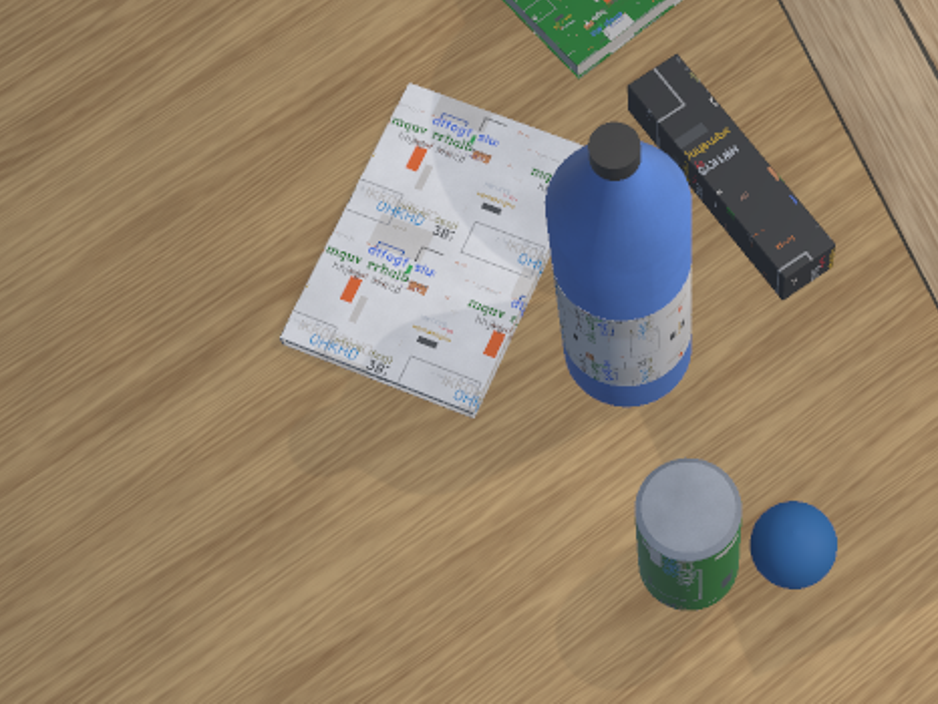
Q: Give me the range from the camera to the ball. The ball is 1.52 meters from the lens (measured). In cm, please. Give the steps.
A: Depth ≈ 152.0 cm, as given
No estimate is needed, so the answer is 152.0 cm.
